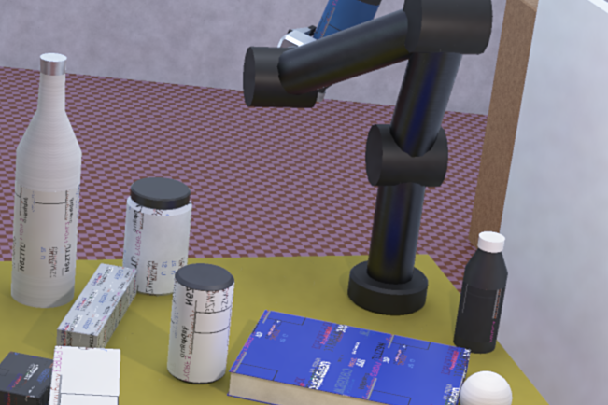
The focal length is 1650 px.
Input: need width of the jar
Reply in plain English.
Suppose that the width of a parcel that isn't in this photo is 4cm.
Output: Probably around 8cm.
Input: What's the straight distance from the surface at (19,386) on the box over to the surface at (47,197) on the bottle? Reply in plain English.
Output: Roughly 27cm in a straight line.
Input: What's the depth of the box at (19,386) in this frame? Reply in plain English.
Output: About 173cm from the camera.
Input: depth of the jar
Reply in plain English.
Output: 199cm.
